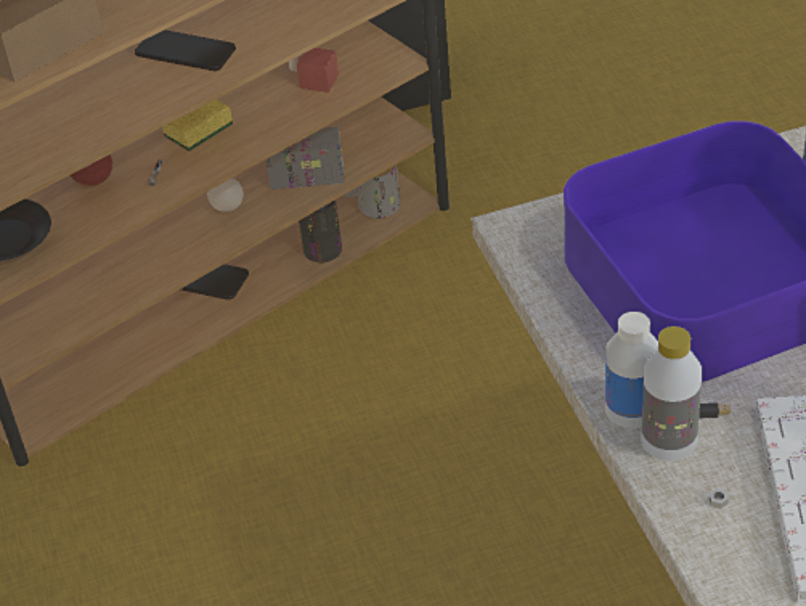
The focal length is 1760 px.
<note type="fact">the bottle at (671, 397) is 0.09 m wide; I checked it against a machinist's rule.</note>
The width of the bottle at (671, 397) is 0.09 m.
